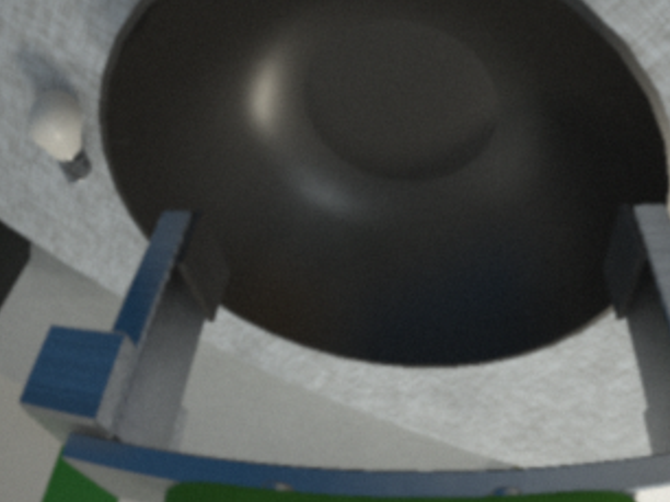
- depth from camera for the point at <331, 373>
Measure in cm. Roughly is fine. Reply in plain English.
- Around 42 cm.
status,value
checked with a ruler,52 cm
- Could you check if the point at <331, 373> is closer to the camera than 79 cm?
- yes
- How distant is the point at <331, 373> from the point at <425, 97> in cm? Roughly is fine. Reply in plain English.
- It comes to 33 cm.
